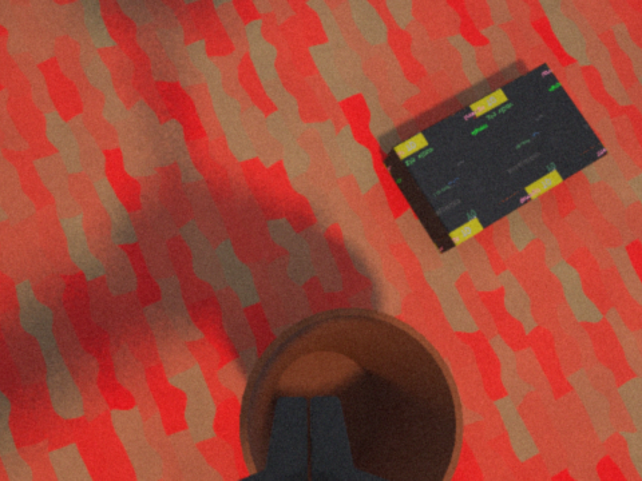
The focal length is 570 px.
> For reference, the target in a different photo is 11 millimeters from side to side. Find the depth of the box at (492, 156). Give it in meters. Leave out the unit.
0.327
